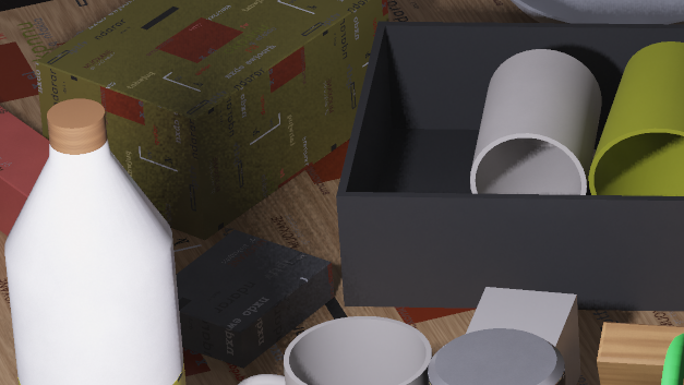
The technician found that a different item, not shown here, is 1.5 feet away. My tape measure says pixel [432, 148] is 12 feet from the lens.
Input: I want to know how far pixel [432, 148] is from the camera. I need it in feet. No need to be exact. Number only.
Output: 12
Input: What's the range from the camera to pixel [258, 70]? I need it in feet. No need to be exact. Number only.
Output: 12
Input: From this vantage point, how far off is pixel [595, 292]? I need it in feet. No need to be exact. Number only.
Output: 11
